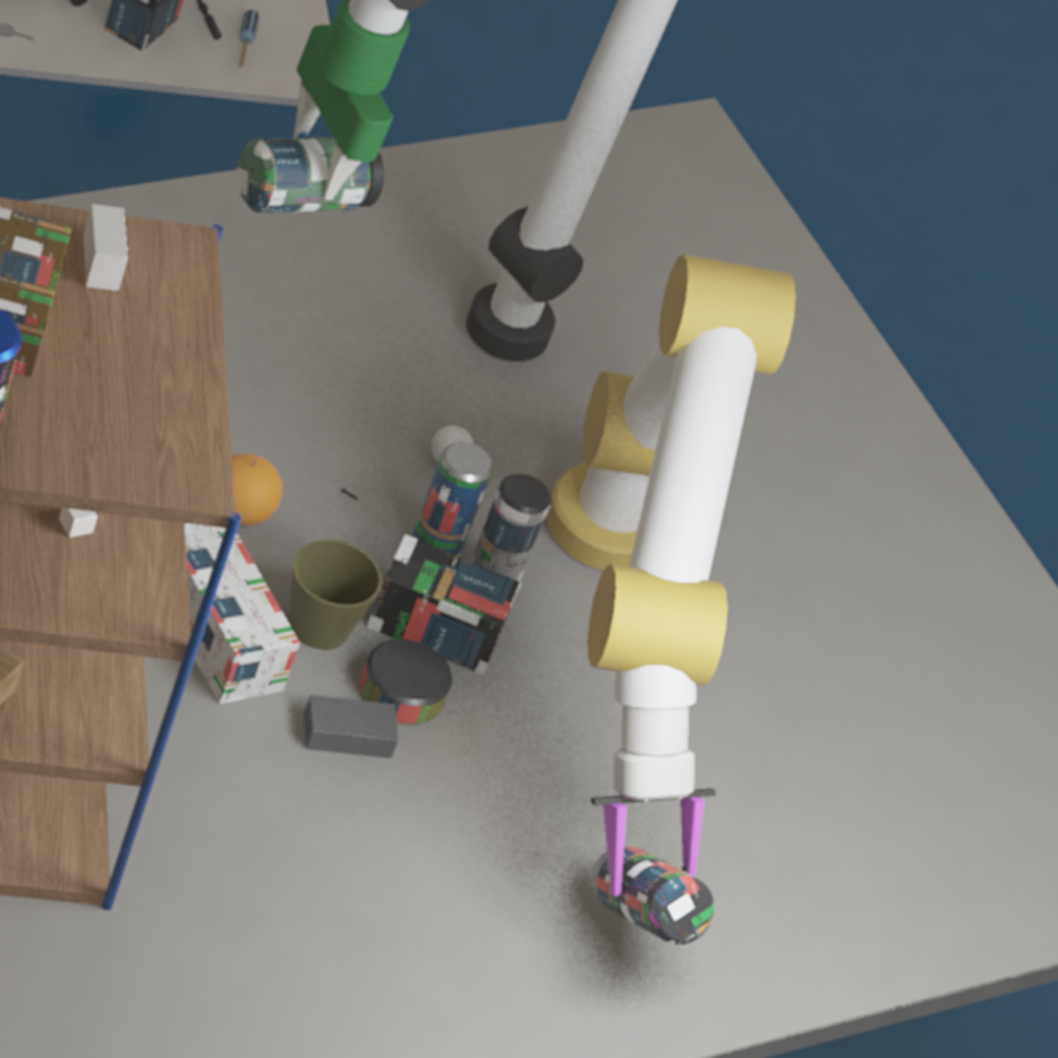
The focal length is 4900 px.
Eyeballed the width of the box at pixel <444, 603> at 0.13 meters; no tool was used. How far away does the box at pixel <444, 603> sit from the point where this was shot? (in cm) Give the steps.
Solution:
Actual size ≈ 12.3 cm
Edge pixels: (384, 580), (502, 628)
Apparent size = √((502 − 384)² + (628 − 580)²) = 127 px
Distance = focal length × actual size / apparent size = 4900 × 12.3 / 127 = 474.6 cm
